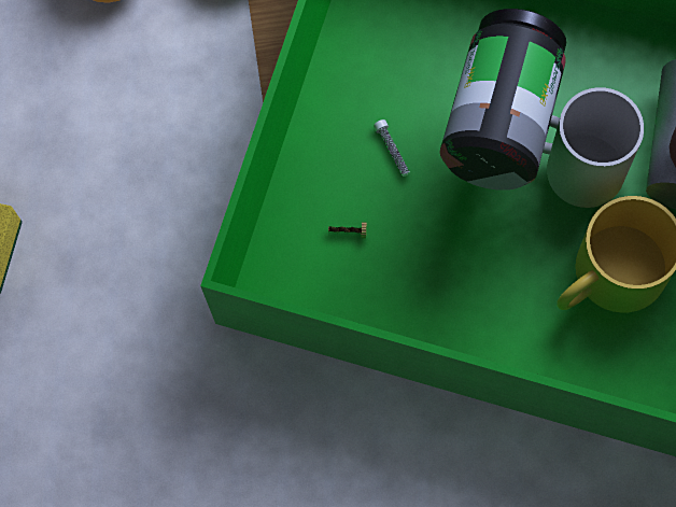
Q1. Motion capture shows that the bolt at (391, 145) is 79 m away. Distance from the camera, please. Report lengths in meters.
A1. Roughly 1.4 m. The 79 m figure must have the wrong number or unit.

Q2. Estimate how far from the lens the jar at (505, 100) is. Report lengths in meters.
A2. 1.24 m

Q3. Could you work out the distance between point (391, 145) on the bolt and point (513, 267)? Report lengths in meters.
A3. 0.16 m

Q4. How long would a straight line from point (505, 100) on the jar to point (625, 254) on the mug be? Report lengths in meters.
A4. 0.21 m

